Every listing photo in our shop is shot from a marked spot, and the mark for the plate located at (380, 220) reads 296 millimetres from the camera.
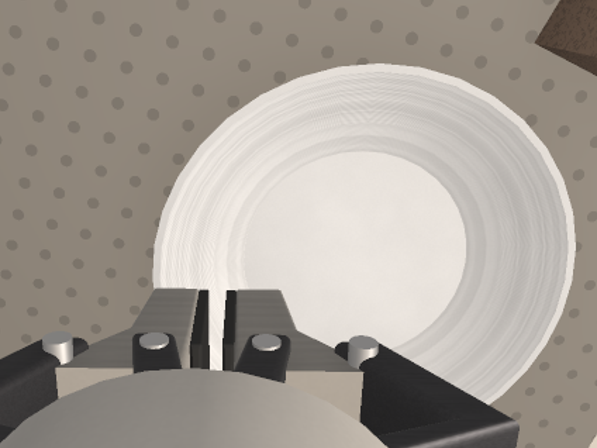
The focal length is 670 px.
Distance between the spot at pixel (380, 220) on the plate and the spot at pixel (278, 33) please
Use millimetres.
The distance from the spot at pixel (380, 220) on the plate to the spot at pixel (278, 33) is 90 millimetres.
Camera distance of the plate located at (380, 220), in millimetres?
The z-distance from the camera to the plate located at (380, 220) is 296 millimetres.
